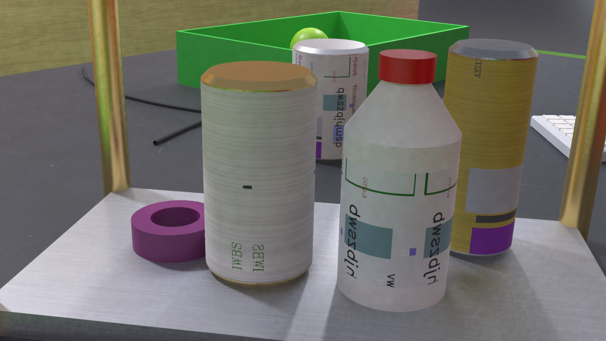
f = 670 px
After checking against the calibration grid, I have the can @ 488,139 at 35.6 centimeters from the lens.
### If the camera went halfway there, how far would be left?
17.8 centimeters

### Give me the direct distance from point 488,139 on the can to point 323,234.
11.6 centimeters

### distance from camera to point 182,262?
37.1 centimeters

